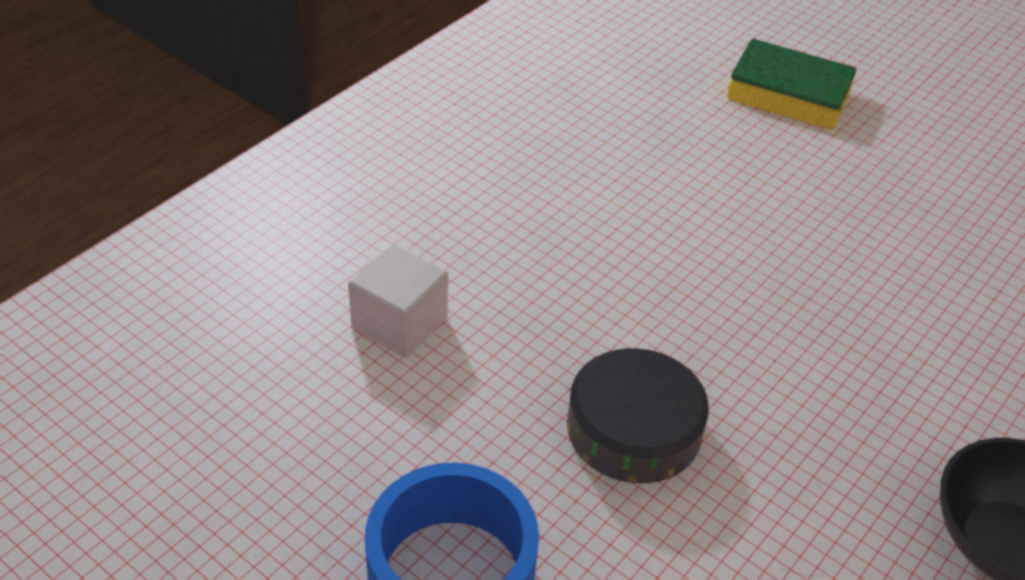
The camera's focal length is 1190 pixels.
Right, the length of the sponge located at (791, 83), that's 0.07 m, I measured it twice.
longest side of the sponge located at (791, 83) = 0.07 m
